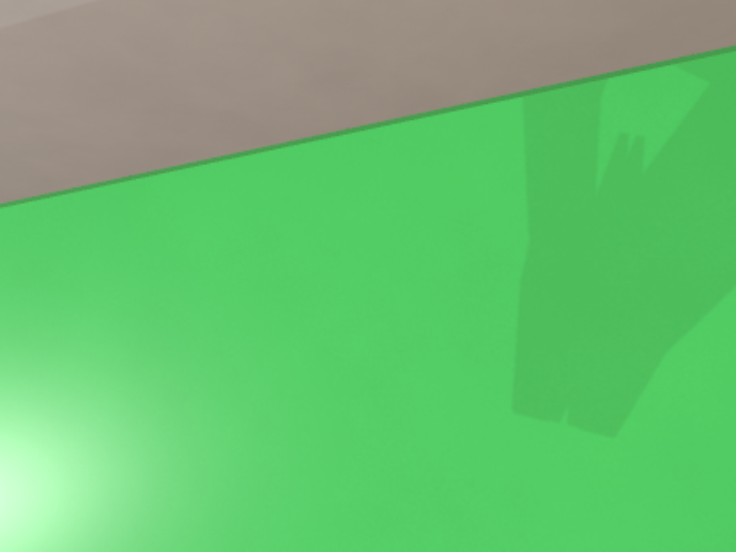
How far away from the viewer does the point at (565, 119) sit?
129 millimetres.
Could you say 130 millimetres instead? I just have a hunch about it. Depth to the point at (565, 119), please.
129 millimetres.
